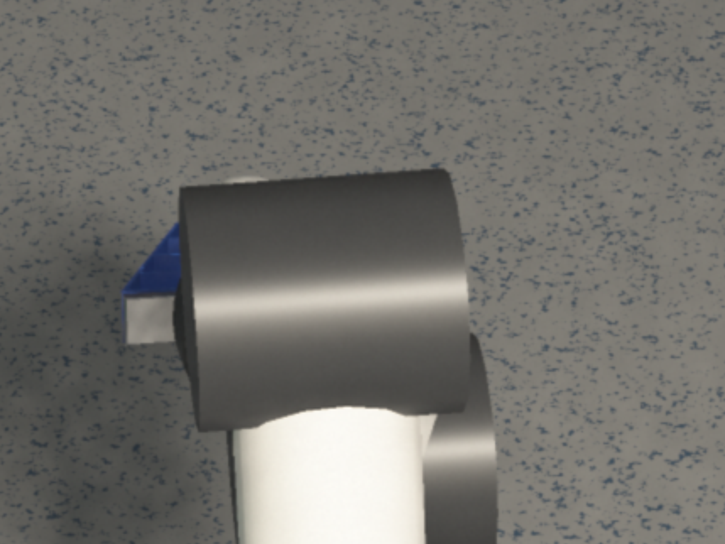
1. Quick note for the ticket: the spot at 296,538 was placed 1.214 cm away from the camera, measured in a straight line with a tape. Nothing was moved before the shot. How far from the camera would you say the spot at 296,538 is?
1.214 cm can't be right. It looks like about 1.214 metres.
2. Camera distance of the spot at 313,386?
1.188 metres
